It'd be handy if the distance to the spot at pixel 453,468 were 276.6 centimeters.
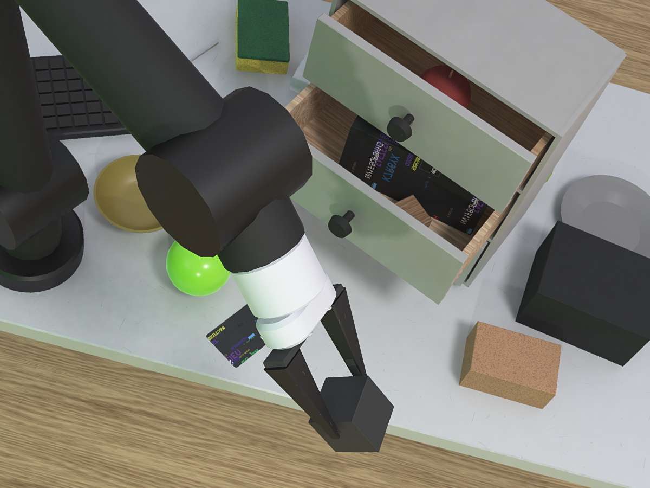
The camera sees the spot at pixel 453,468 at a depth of 218.6 centimeters.
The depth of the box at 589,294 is 125.9 centimeters.
